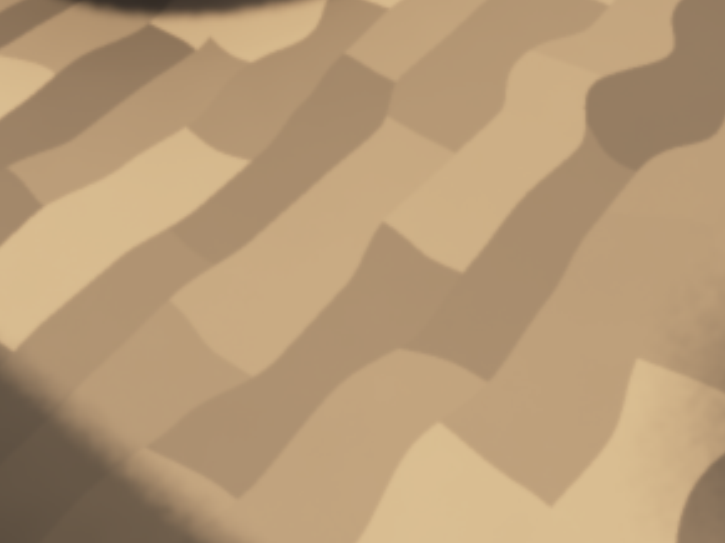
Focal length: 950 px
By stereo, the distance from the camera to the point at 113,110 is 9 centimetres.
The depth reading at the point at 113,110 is 9 centimetres.
